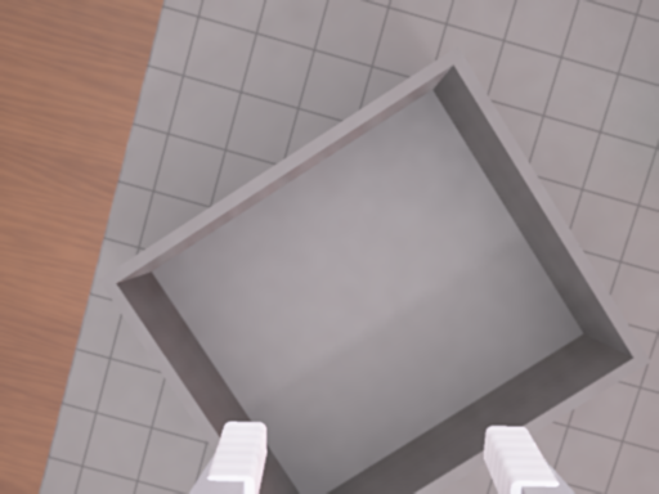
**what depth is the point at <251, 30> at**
Approx. 33.1 cm.

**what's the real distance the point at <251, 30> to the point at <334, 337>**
Approx. 20 cm.

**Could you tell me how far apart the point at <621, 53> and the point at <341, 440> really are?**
Approx. 30.2 cm.

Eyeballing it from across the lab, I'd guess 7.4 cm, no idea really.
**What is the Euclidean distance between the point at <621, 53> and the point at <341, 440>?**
Approx. 30.2 cm.

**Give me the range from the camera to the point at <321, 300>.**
Approx. 33.9 cm.

